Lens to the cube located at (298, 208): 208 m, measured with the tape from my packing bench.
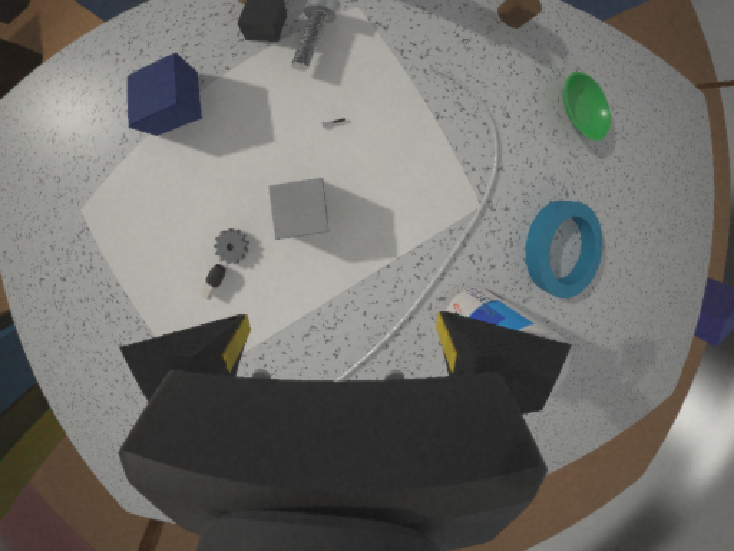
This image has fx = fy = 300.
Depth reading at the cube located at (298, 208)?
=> I think there's been a mix-up: it looks like 208 millimetres, not 208 m.
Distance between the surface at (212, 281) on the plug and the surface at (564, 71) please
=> Just about 443 millimetres.
